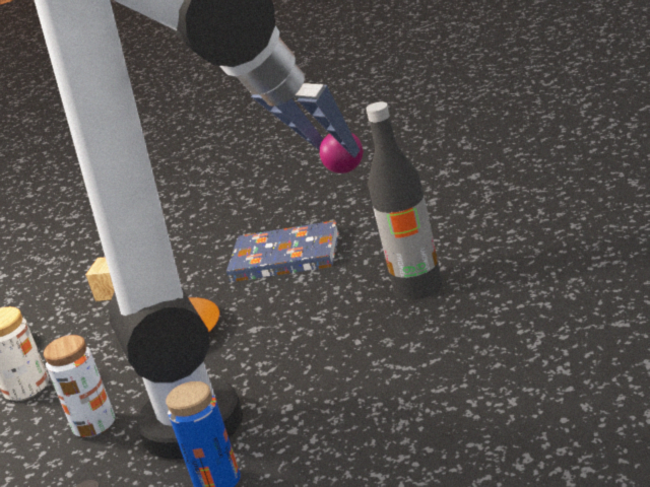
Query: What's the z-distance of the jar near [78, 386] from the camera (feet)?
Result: 5.6 feet
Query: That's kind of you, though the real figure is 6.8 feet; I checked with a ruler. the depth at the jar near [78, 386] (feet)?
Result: 6.8 feet
